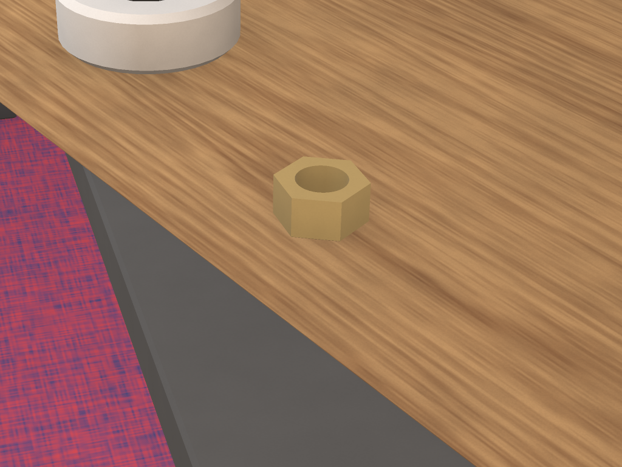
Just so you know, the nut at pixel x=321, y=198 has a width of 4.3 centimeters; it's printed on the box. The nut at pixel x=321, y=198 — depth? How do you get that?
Actual size = 4.3 cm, as given
Opposite edges: (273, 194), (369, 202)
Size in pixels = sqrt((369 - 273)^2 + (202 - 194)^2) = 96 px
Focal length ≈ 1420 px
Distance from the camera = focal length * actual size / size in pixels = 1420 * 4.3 / 96 = 63.6 cm
